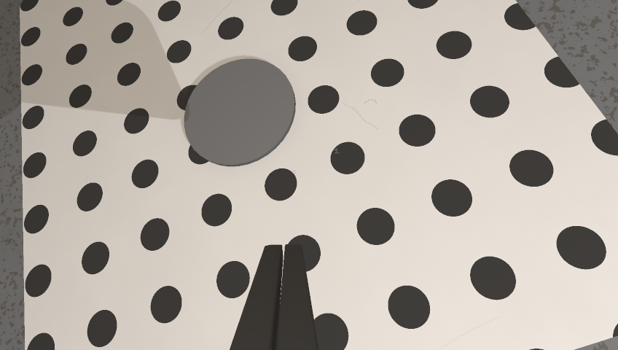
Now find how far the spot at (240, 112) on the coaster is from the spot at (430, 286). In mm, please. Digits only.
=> 169
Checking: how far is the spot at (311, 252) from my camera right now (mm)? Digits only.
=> 202
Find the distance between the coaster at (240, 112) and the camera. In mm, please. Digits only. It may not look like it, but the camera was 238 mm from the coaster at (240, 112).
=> 238
